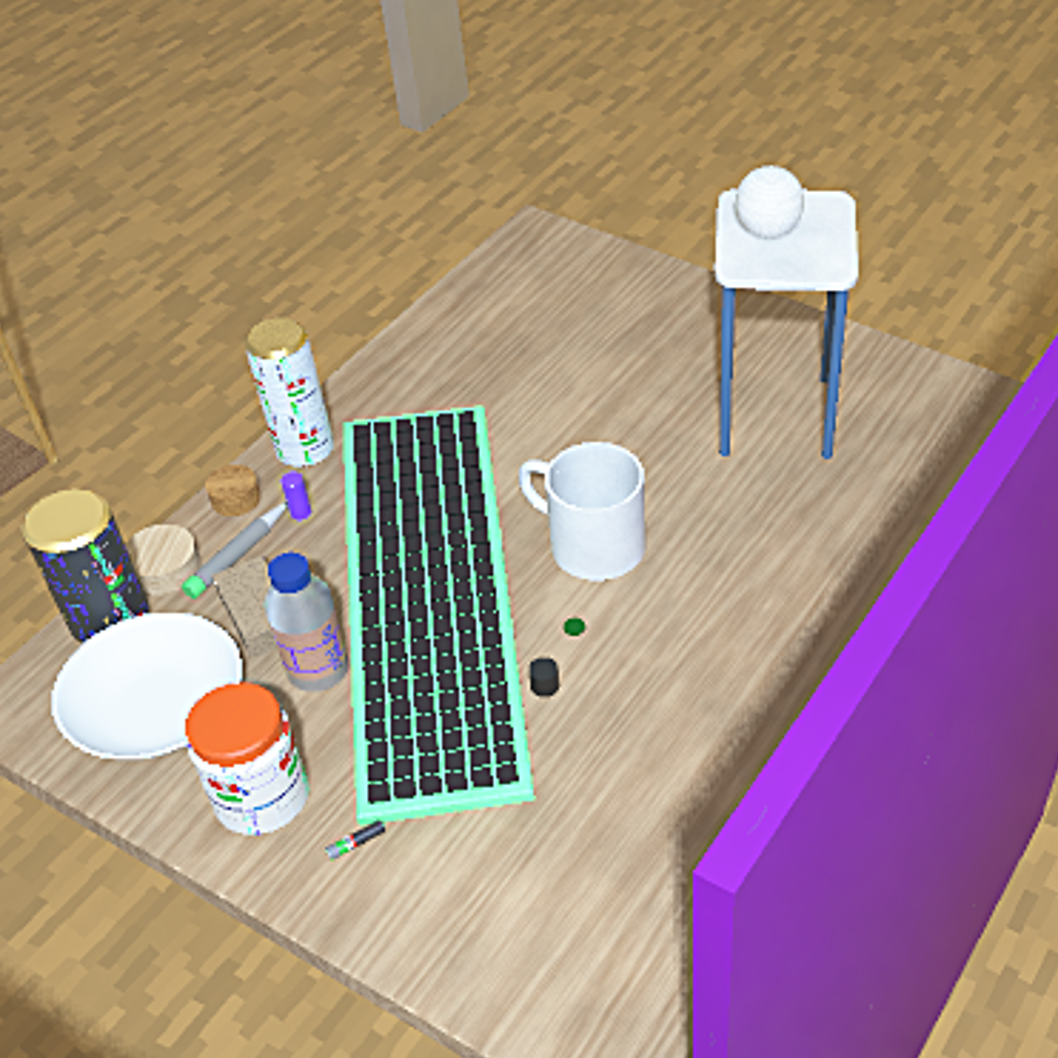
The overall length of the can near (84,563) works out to 0.112 metres.
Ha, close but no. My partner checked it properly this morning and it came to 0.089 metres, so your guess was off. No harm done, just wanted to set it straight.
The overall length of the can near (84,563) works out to 0.089 metres.
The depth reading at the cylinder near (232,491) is 1.043 metres.
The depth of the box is 0.971 metres.
